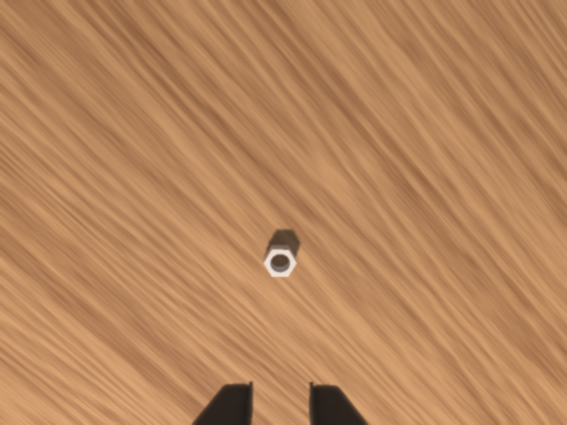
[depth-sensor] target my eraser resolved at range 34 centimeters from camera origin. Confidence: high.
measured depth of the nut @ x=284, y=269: 17.8 centimeters
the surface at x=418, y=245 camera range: 18 centimeters
